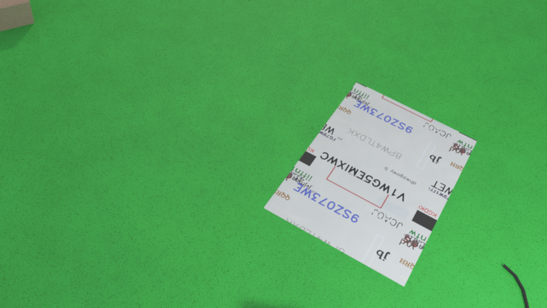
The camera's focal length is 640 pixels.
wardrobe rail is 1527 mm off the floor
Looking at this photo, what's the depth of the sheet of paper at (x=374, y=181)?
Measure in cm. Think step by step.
True span ≈ 20.9 cm
Opposite edges: (308, 147), (440, 213)
Span in pixels = √((440 − 308)² + (213 − 147)²) = 148 px
Distance = focal length × true span ÷ span in pixels = 640 × 20.9 ÷ 148 = 90.4 cm
